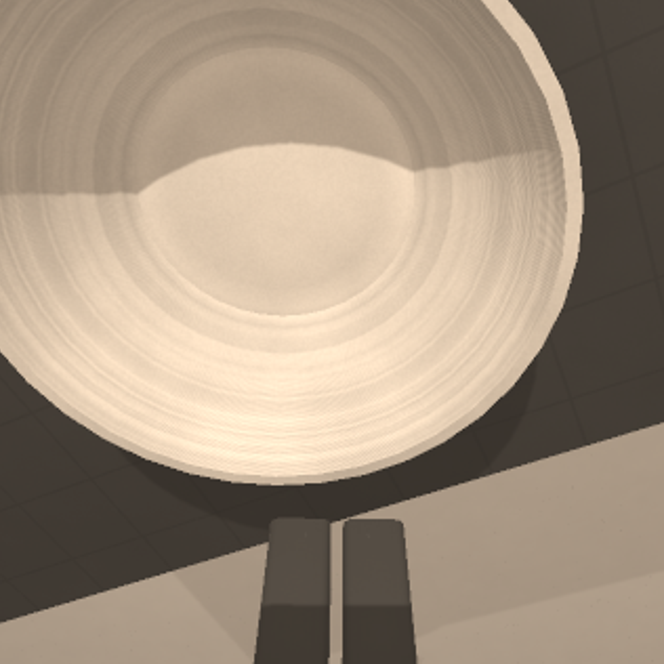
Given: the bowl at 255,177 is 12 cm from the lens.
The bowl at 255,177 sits 12 cm from the camera.
